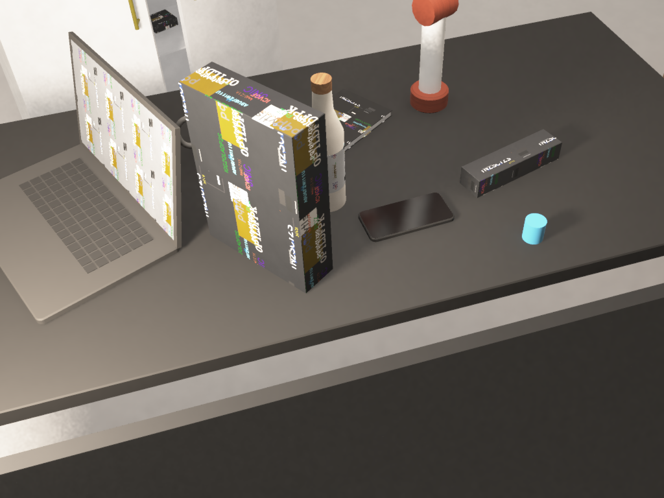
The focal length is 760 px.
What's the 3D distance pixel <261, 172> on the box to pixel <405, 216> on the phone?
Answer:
~30 cm
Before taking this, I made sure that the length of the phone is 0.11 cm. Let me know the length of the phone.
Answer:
About 14 cm, going by the photo. Is 0.11 cm a typo?
